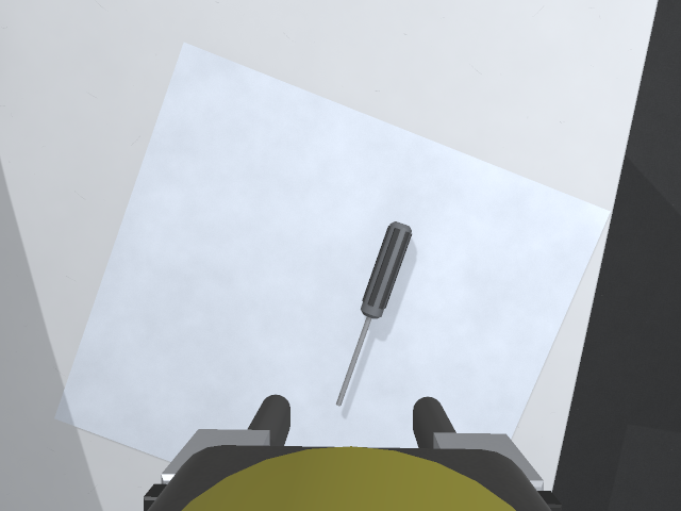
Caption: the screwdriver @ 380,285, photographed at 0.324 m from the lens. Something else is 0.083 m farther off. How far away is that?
0.407 m.

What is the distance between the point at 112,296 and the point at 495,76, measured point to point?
0.362 m.

